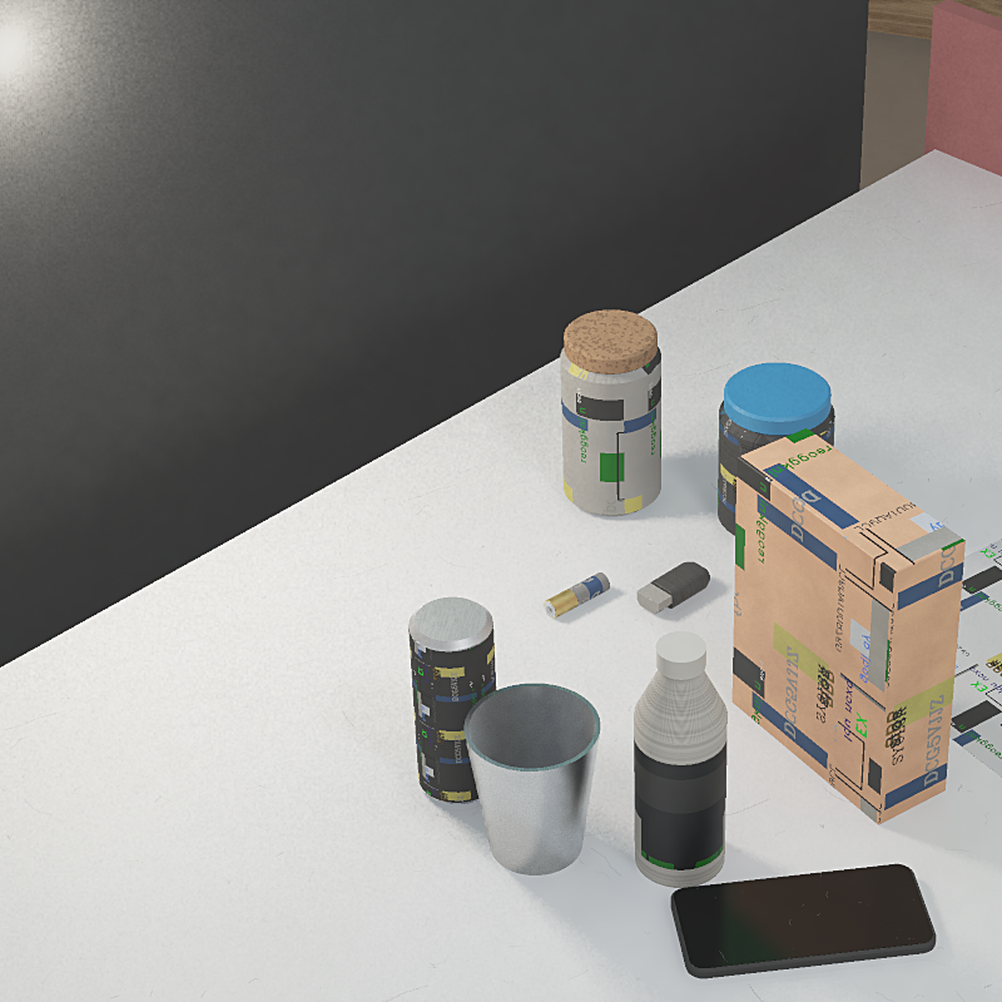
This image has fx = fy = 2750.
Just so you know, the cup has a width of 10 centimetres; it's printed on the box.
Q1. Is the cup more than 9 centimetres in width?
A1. Yes

